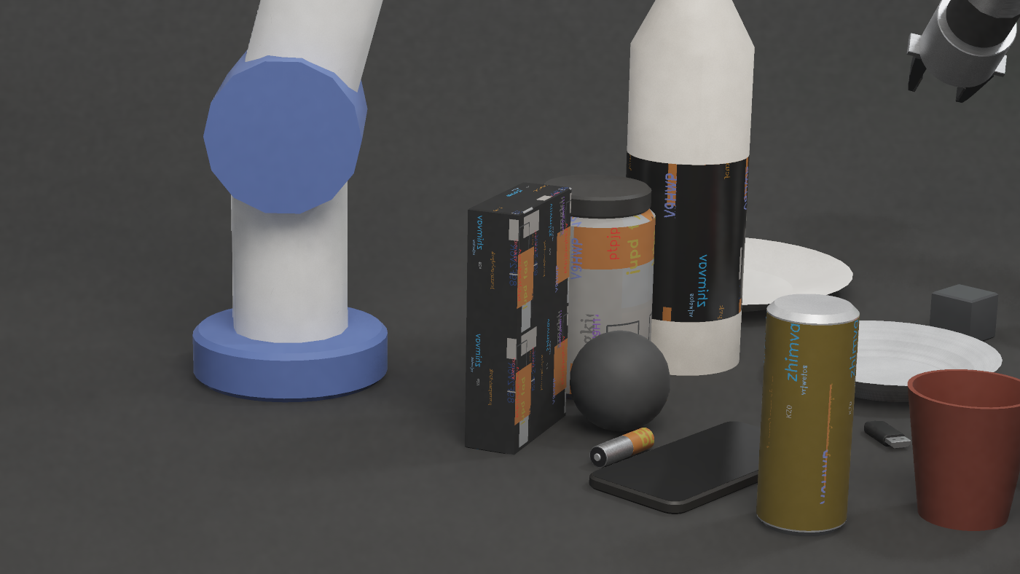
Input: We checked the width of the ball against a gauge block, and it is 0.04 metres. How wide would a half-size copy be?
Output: 0.02 metres
